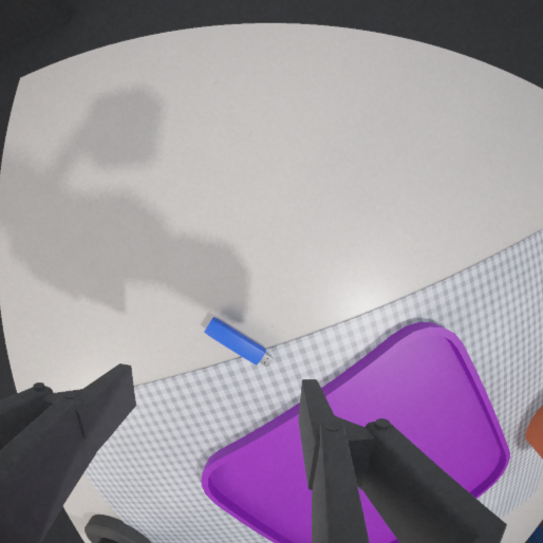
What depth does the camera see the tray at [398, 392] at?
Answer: Roughly 7.6 in
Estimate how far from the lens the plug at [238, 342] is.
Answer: Roughly 7.3 in
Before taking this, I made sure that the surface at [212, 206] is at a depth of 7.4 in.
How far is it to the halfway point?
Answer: 3.7 in
